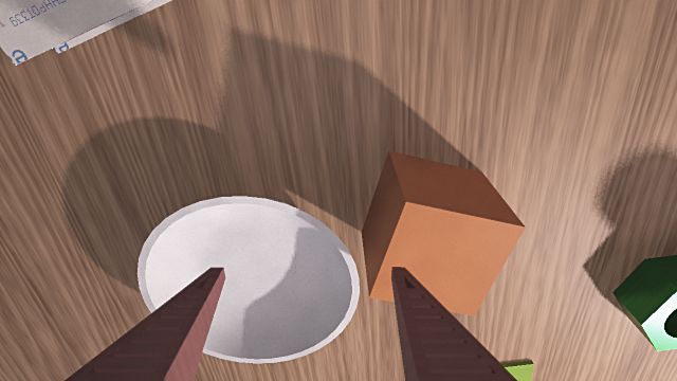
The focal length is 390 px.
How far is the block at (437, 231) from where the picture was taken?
4.8 inches

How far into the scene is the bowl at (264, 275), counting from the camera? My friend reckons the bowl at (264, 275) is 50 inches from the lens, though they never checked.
6.9 inches

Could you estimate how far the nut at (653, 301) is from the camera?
6.7 inches

